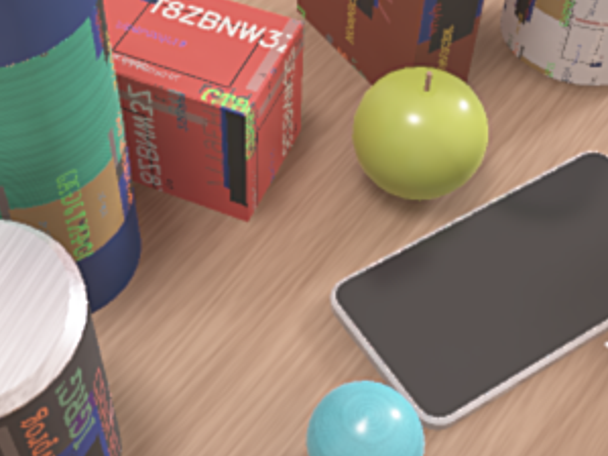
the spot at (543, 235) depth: 18 inches
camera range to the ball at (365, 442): 14 inches
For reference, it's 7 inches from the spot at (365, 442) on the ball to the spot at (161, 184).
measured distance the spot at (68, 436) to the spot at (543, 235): 10 inches
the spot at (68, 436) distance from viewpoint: 13 inches
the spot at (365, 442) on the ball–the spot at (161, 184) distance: 7 inches
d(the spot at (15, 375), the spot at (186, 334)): 6 inches
